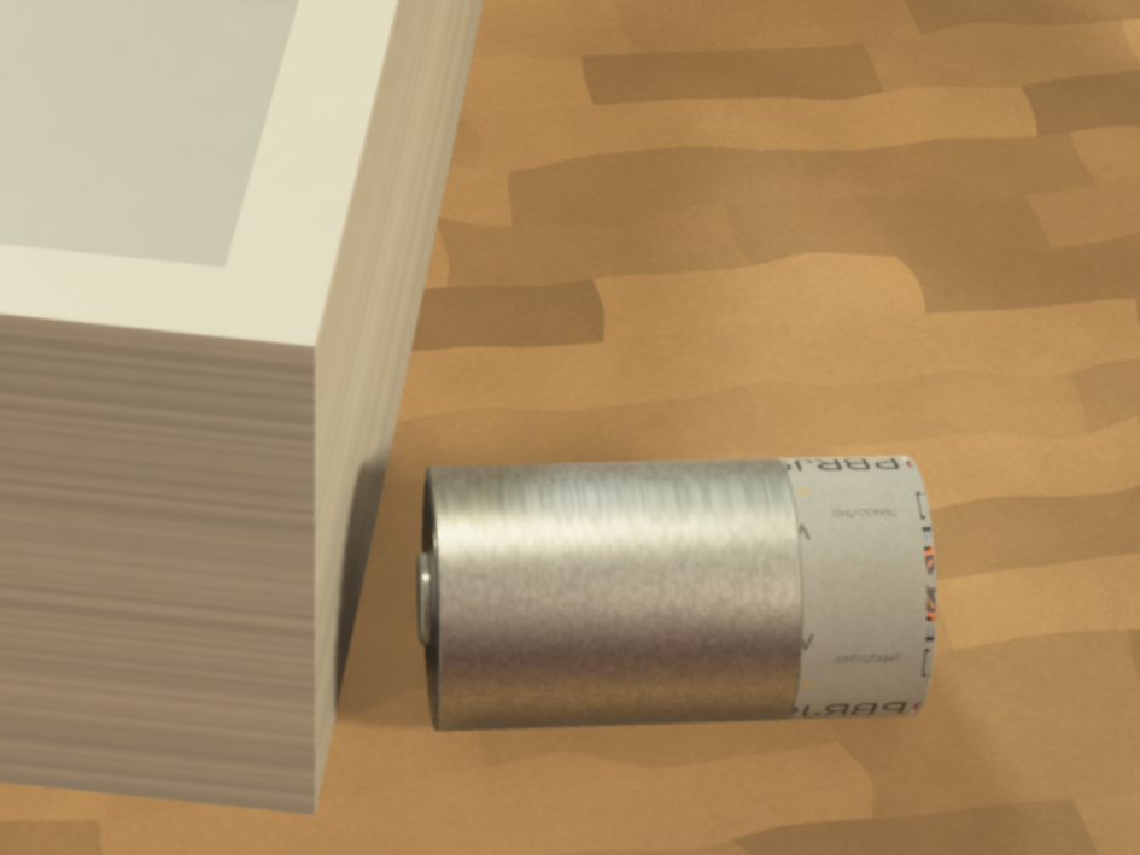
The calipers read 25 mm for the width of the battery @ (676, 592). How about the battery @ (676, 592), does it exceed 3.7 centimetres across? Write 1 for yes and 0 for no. 0
